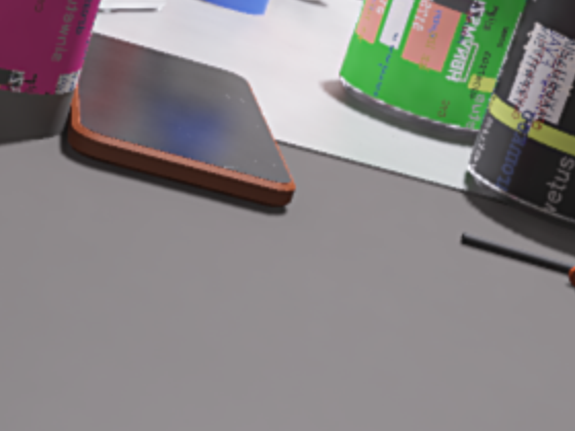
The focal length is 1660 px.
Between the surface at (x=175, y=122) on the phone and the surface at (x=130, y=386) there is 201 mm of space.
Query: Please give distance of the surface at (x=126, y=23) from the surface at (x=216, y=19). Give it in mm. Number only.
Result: 87
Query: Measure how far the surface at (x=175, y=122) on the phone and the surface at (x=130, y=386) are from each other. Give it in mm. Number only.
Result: 201
